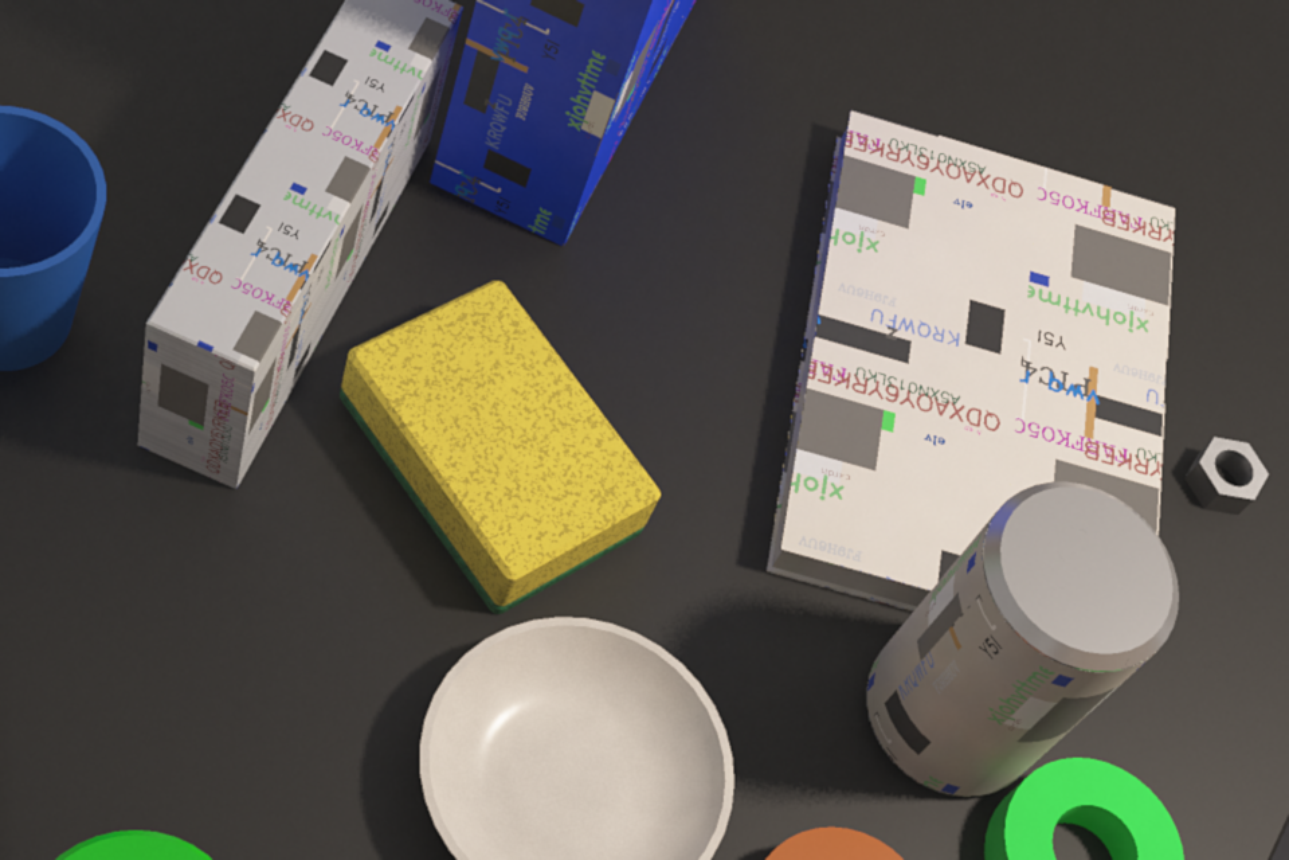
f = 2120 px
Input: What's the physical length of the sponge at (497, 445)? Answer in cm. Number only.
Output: 10.8
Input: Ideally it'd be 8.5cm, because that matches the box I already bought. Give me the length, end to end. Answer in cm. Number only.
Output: 10.8
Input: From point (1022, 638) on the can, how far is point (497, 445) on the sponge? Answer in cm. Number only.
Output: 19.9
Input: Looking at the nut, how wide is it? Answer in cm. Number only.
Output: 3
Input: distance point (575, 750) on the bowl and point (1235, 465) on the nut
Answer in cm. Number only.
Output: 30.4
